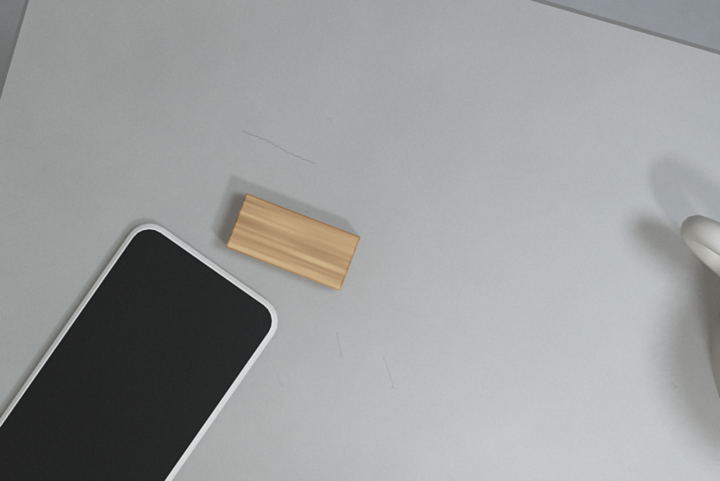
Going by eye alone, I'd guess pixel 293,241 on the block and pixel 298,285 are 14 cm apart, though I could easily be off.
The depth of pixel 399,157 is 72.8 cm.
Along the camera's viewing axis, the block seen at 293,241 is 70.8 cm out.
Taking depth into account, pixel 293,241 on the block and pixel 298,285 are 2.6 cm apart.
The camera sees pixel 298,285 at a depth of 72.8 cm.
